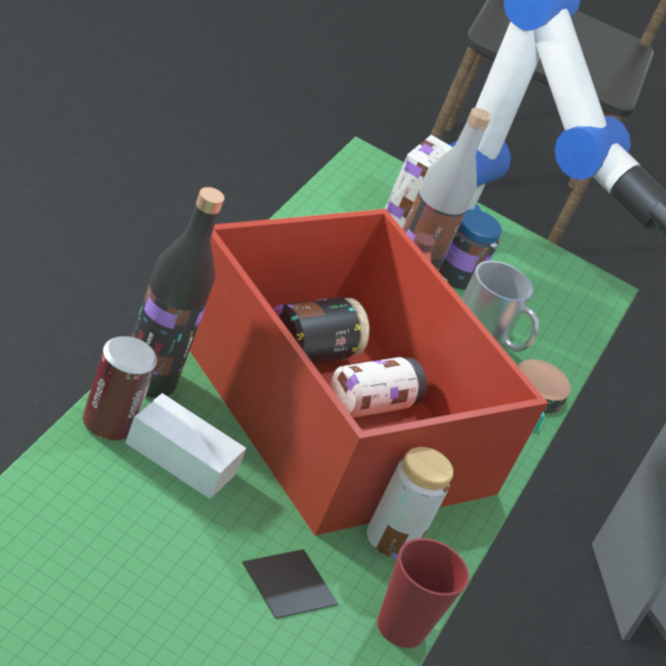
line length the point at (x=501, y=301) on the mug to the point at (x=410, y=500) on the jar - 0.48 m.
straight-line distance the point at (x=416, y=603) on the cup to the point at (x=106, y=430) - 0.44 m.
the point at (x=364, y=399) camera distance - 2.23 m.
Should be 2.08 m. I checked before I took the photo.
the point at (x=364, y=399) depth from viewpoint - 2.08 m.
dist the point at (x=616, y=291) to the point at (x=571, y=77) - 0.39 m.
